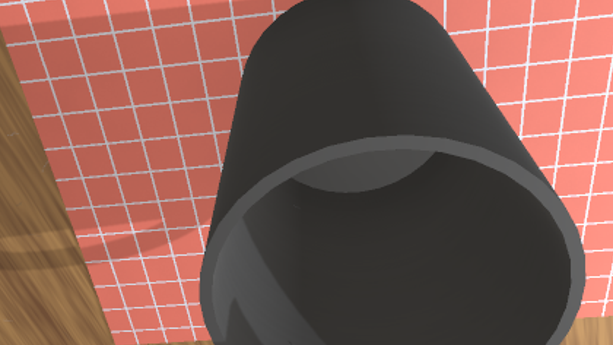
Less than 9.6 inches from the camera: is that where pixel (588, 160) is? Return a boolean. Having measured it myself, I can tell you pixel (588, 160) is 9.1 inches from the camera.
True

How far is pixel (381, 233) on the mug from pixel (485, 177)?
It comes to 1.7 inches.

